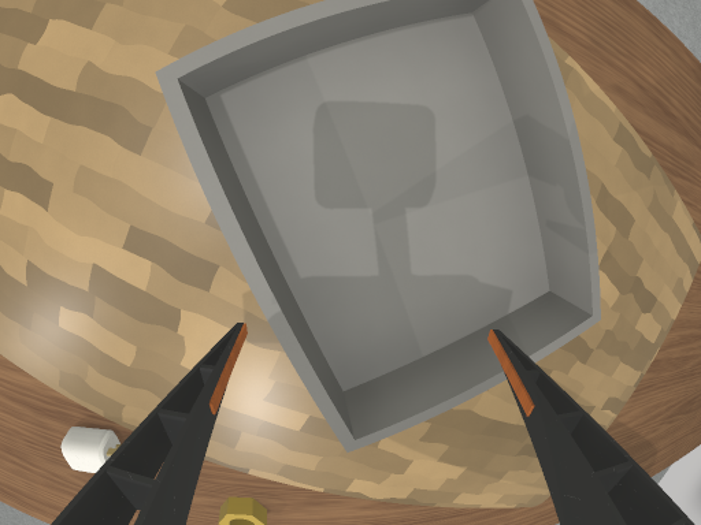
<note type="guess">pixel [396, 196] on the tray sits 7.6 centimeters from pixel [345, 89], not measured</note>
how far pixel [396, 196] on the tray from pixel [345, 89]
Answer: Roughly 5.6 centimeters.
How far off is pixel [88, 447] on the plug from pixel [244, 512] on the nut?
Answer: Roughly 11.8 centimeters.
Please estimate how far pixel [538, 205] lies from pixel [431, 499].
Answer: Roughly 24.6 centimeters.
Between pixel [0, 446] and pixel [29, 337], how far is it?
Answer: Roughly 16.8 centimeters.
